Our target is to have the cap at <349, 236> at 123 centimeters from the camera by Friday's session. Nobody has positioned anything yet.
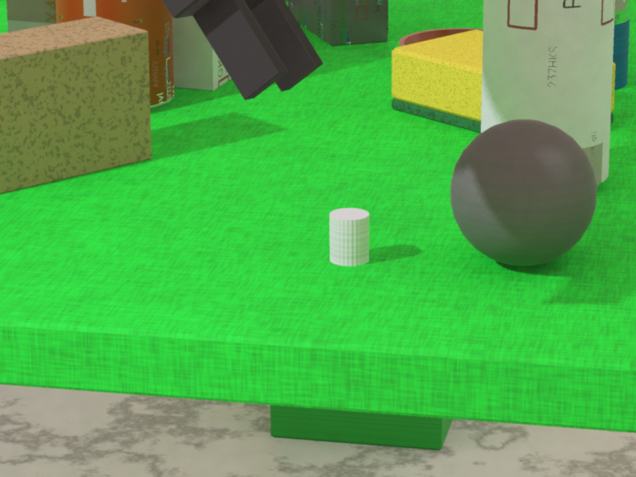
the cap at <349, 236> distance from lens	102.1 centimeters
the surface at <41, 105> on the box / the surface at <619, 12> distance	36.7 centimeters
